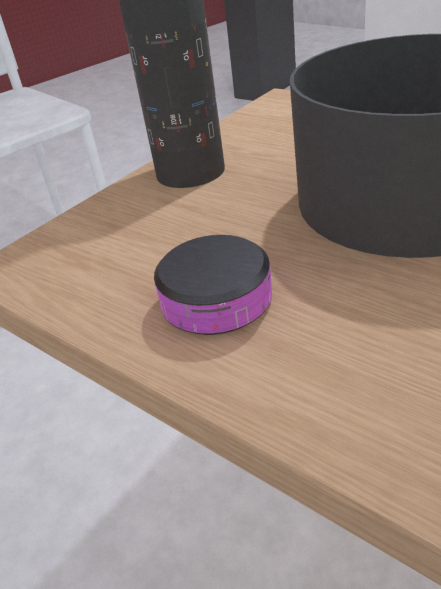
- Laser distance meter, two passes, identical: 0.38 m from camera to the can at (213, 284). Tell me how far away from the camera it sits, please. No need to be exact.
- 0.38 m
